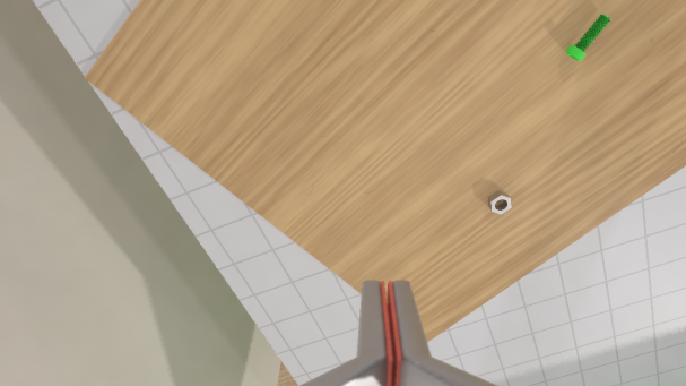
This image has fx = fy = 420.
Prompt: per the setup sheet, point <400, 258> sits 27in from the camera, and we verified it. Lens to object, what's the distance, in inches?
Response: 27in

